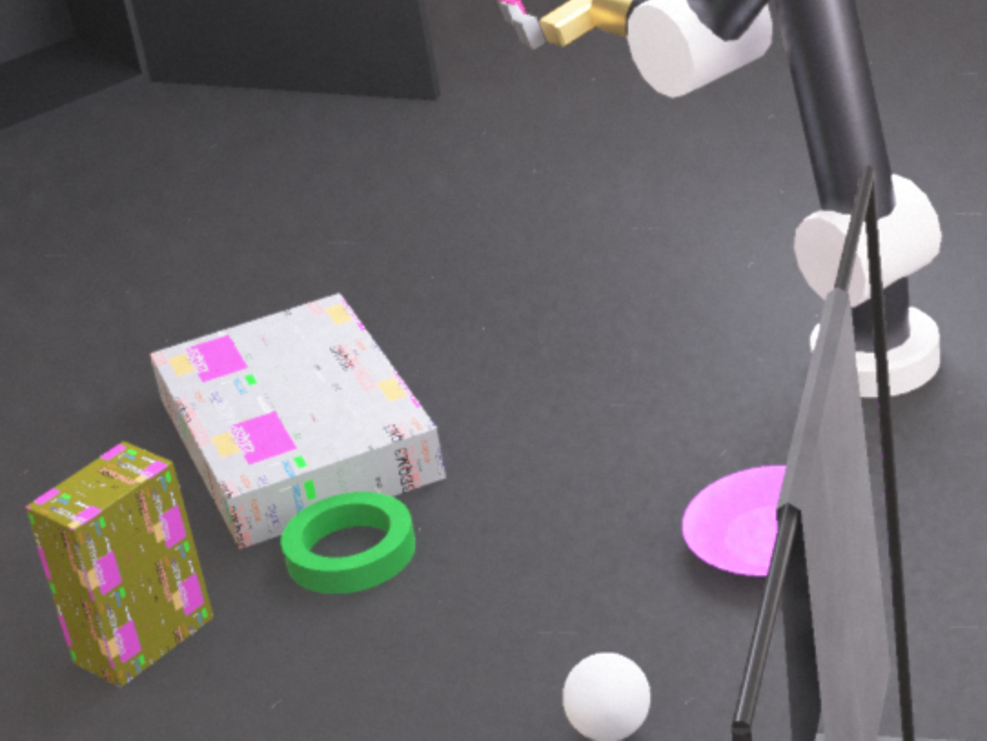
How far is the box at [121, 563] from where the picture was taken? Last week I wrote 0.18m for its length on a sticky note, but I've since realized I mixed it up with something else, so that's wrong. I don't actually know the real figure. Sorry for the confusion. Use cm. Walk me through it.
True size ≈ 16.9 cm
Edges: (92, 463), (153, 661)
Size in pixels = √((153 − 92)² + (661 − 463)²) = 207 px
Focal length ≈ 2310 px
Distance from the camera = focal length × true size ÷ size in pixels = 2310 × 16.9 ÷ 207 = 188.6 cm
